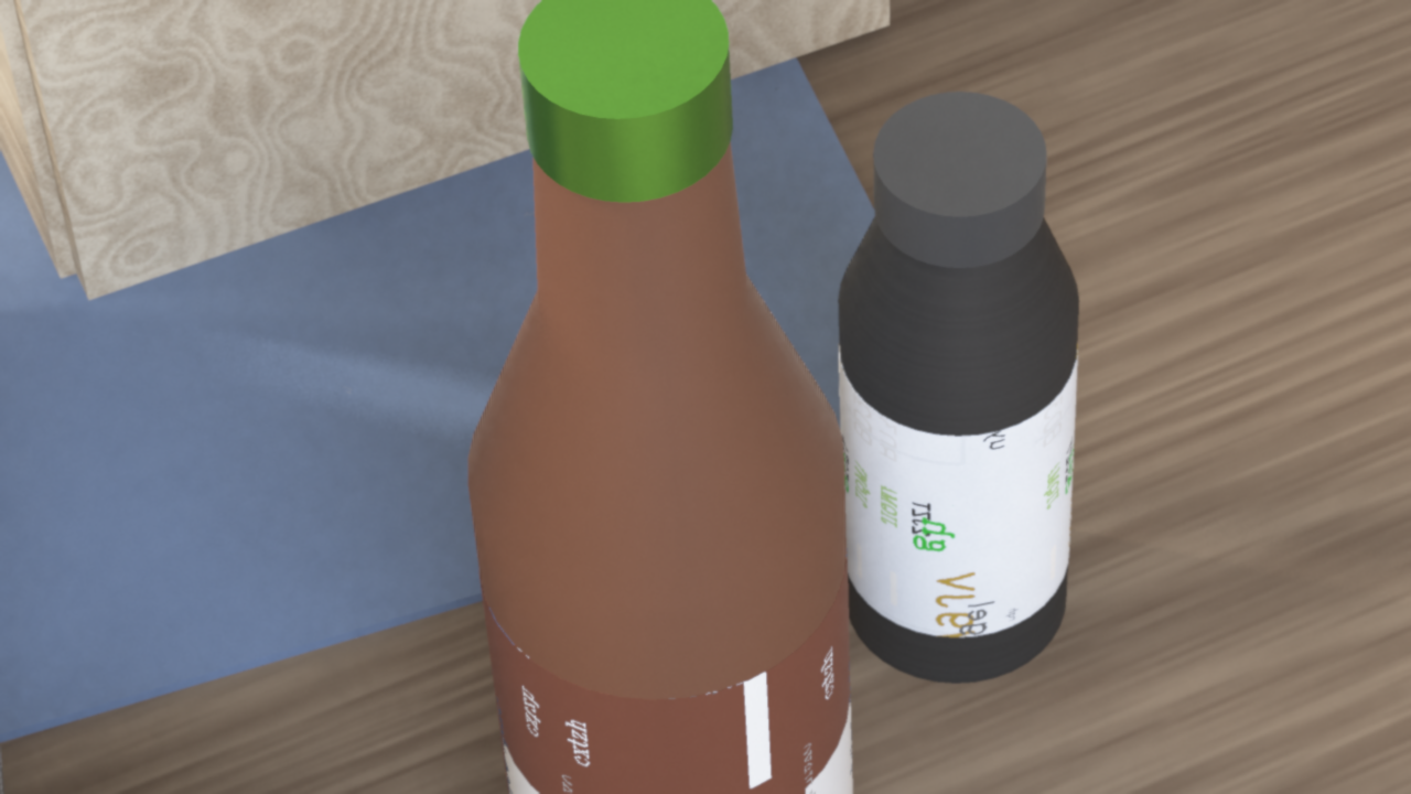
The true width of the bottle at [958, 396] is 4.2 cm.
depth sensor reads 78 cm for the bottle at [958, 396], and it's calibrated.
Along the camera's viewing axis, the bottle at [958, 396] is 78 cm out.
